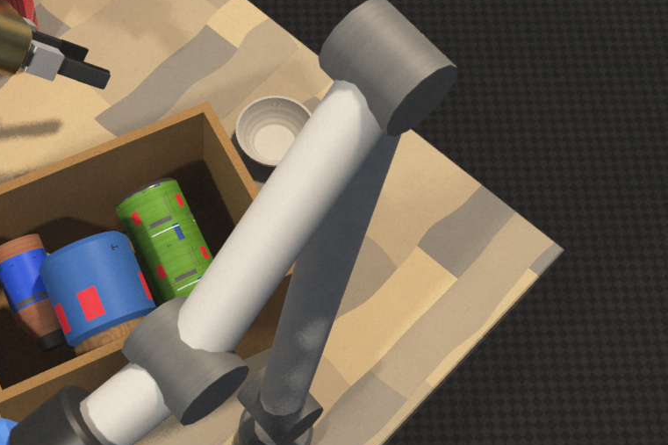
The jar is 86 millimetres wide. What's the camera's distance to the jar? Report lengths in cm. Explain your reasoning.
Real size = 8.6 cm (from the question)
Edge pixels: (54, 308), (141, 272)
Size in pixels = √((141 - 54)² + (308 - 272)²) = 94 px
Focal length ≈ 1300 px
Depth = focal length × real size / size in pixels = 1300 × 8.6 / 94 = 118.9 cm
